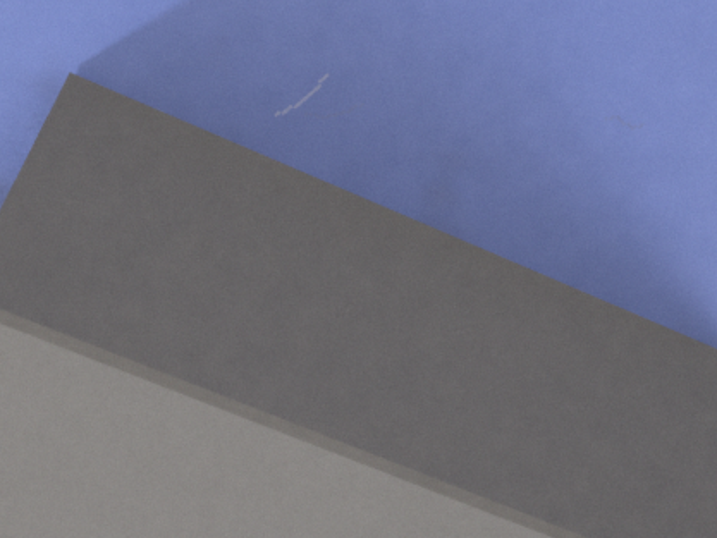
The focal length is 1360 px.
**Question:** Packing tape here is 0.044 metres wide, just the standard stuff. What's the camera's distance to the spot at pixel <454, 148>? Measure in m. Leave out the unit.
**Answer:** 0.163

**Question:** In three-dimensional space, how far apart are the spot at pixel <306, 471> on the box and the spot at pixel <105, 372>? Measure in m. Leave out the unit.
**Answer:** 0.019

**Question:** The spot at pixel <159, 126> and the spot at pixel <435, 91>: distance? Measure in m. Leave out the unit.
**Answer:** 0.032

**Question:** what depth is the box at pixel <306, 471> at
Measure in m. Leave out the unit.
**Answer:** 0.116

